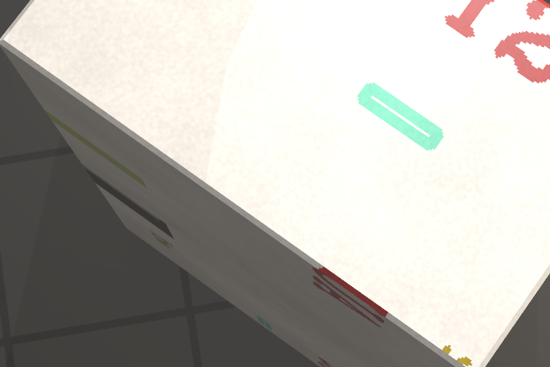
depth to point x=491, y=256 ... 25.6 centimetres
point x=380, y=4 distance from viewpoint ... 26.4 centimetres
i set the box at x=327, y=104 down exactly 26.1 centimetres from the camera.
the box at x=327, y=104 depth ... 26.1 centimetres
